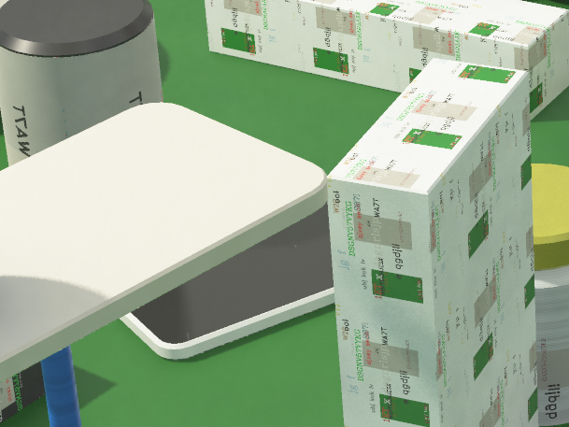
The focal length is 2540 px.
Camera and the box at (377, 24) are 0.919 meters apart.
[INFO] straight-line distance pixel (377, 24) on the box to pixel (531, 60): 0.061 meters
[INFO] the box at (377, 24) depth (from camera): 0.919 meters
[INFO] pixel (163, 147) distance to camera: 0.59 meters
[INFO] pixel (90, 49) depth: 0.802 meters
